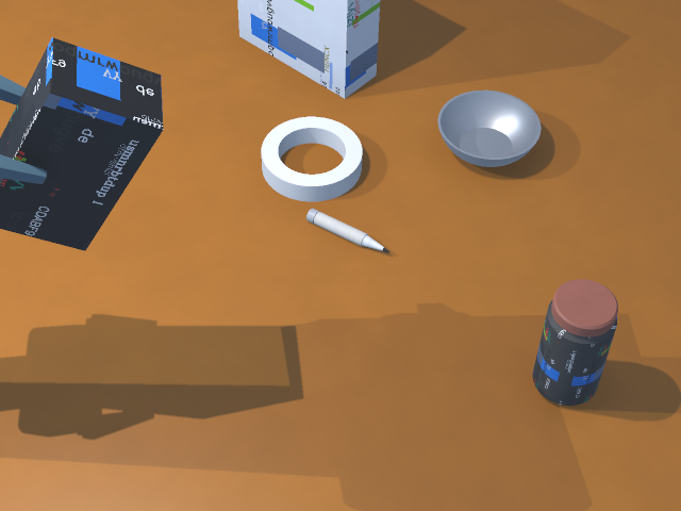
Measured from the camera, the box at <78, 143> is 36.3 inches away.
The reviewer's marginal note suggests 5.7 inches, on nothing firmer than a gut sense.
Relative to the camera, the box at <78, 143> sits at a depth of 36.3 inches.
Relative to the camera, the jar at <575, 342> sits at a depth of 41.7 inches.
